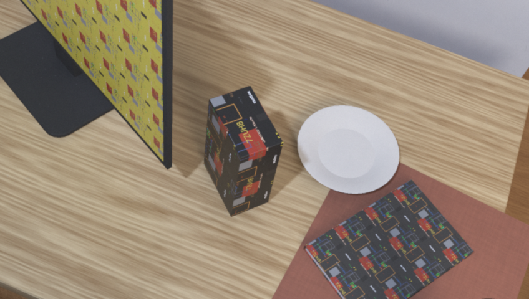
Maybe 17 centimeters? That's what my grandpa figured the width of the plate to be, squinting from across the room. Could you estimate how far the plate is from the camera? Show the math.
Actual size ~ 16.2 cm
Endpoints: (298, 149), (398, 149)
Apparent size = 398 - 298 = 100 px
Focal length ~ 710 px
Distance from the camera = focal length * actual size / apparent size = 710 * 16.2 / 100 = 115.0 cm
